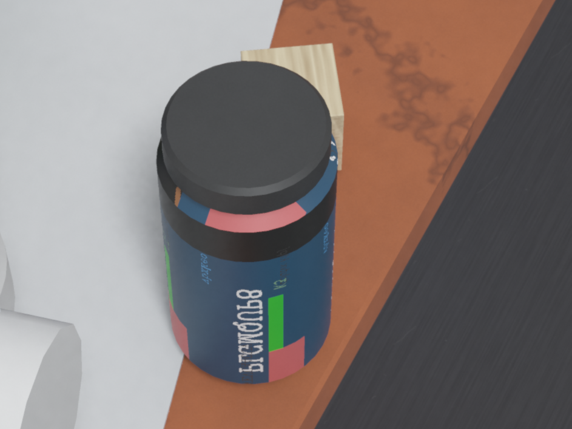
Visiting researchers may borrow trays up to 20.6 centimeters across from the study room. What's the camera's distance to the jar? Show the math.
Physical span: about 6.3 cm
Edge pixels: (162, 222), (335, 222)
Span in pixels = 335 - 162 = 173 px
Focal length: about 1770 px
Distance from the camera = focal length * physical span / span in pixels = 1770 * 6.3 / 173 = 64.5 cm
